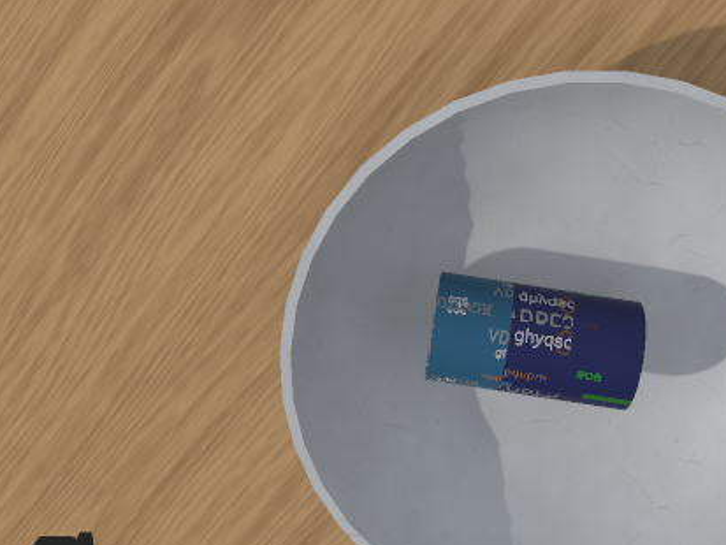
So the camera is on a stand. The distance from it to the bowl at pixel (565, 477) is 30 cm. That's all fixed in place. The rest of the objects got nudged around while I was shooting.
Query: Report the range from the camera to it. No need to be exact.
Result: 30 cm
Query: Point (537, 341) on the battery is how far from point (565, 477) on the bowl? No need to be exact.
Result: About 7 cm
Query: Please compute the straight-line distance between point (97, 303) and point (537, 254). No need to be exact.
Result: About 15 cm
